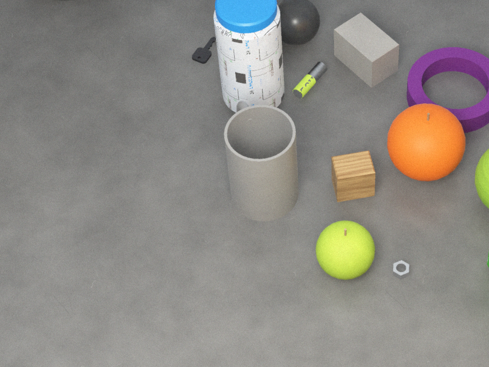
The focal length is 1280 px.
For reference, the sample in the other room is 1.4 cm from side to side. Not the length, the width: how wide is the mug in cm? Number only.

7

